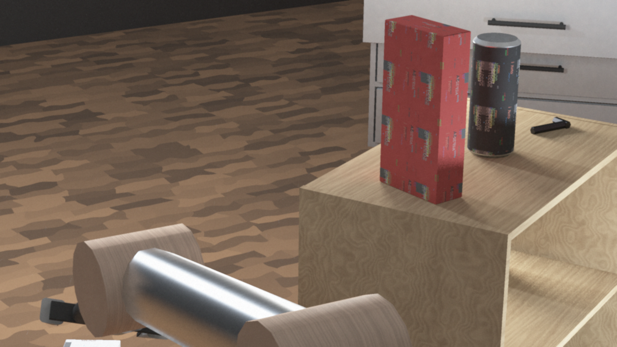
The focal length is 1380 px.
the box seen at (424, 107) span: 0.18 m
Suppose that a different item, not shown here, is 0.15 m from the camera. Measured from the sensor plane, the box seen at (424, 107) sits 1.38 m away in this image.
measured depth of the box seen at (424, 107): 1.38 m
